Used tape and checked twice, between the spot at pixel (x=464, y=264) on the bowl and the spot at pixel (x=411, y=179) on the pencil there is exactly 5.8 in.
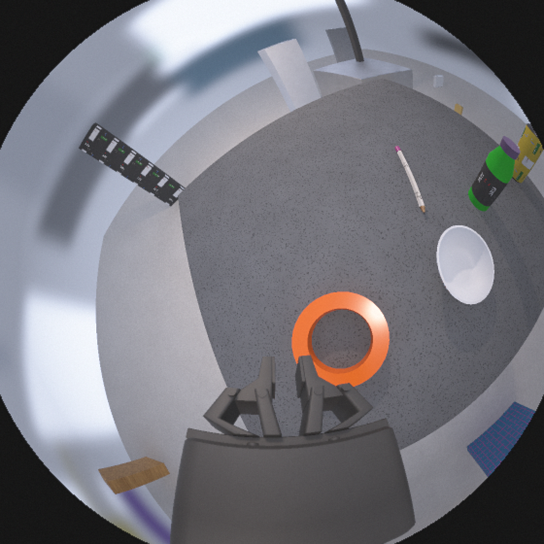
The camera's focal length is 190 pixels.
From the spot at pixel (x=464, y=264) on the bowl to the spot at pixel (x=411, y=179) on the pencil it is 5.8 in.
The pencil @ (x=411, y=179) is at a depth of 7.9 in.
